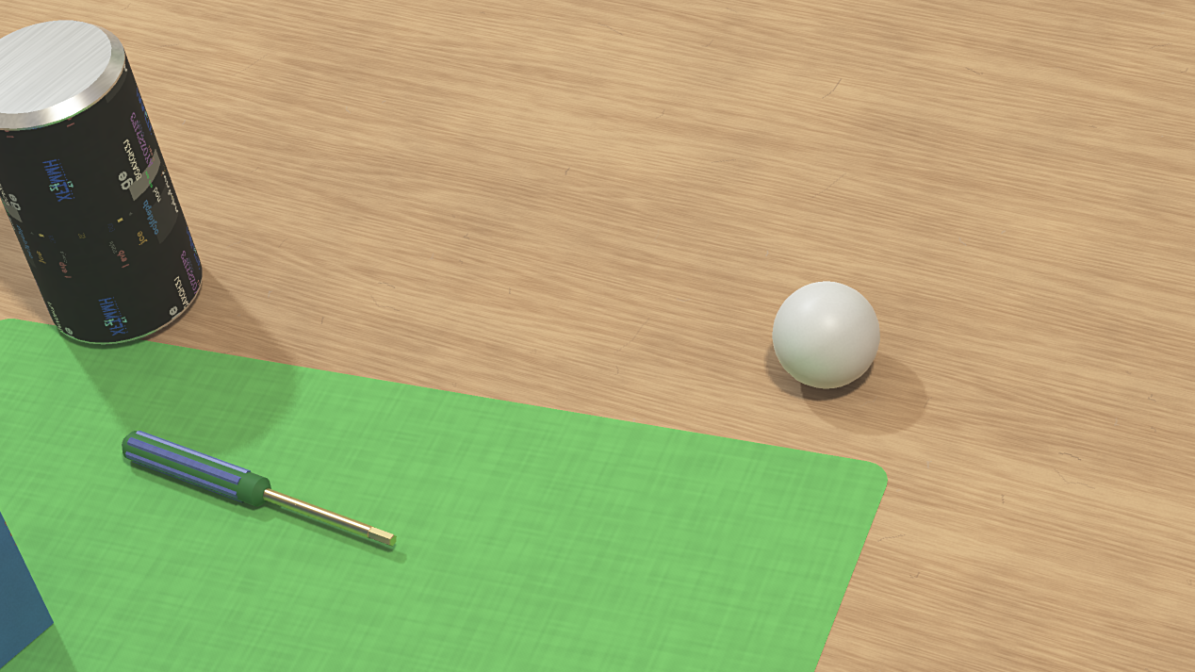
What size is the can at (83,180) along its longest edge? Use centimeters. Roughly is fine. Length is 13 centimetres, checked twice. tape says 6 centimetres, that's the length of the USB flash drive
13
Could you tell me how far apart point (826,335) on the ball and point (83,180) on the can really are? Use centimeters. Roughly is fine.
28
